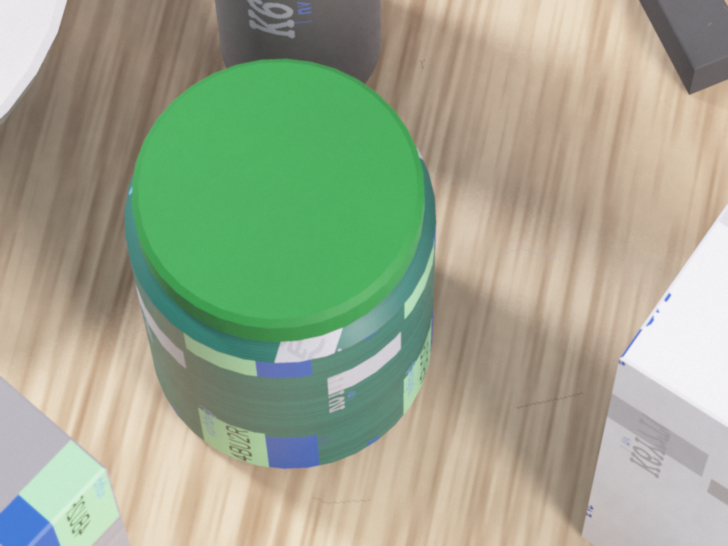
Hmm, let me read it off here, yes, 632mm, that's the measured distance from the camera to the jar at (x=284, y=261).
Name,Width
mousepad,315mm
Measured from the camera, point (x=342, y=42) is 718mm away.
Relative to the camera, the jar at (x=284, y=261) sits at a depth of 632mm.
